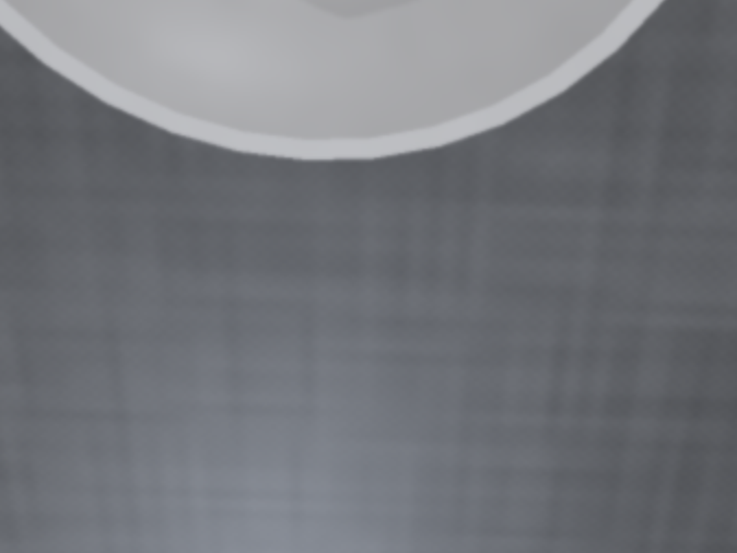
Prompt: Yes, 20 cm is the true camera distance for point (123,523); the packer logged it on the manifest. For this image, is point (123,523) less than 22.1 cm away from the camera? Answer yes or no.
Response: Yes

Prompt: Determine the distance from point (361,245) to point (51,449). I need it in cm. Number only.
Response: 6.1

